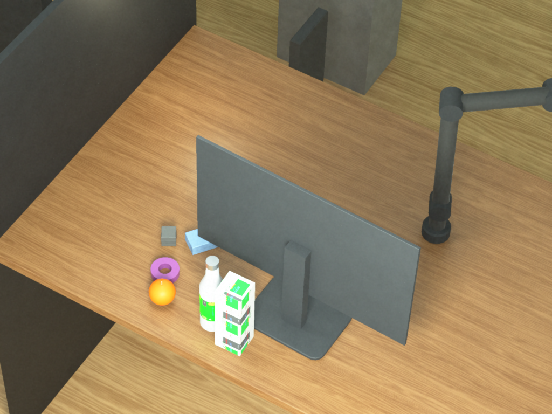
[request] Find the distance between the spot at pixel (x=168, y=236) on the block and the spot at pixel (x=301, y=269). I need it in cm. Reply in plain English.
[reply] The direct distance between the spot at pixel (x=168, y=236) on the block and the spot at pixel (x=301, y=269) works out to 45 cm.
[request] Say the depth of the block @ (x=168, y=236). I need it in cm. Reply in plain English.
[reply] The z-distance from the camera to the block @ (x=168, y=236) is 397 cm.
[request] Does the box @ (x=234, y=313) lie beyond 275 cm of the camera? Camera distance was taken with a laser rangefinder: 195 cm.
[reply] no
